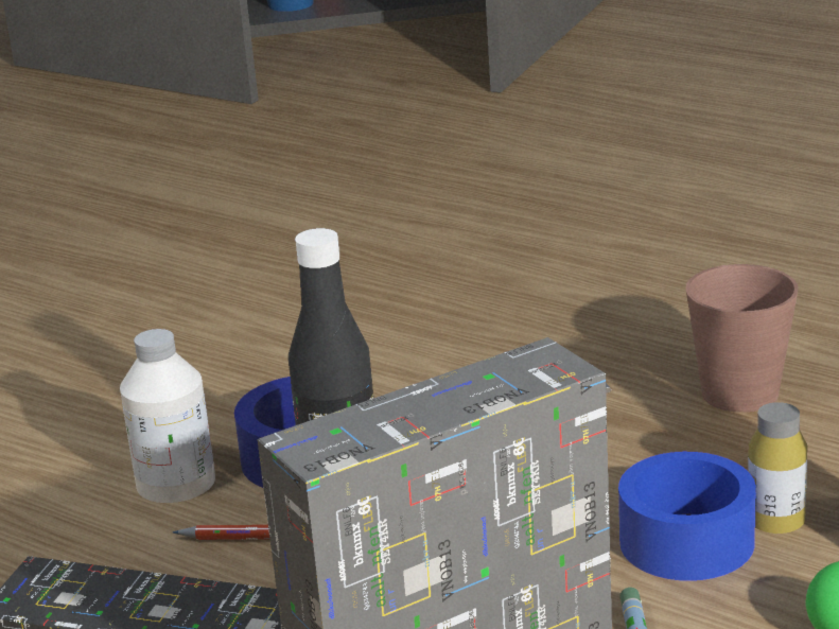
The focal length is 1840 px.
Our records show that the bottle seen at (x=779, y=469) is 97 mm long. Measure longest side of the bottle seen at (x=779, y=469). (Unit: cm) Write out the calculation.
Actual size: about 9.7 cm, as given
So the length is 9.7 cm.
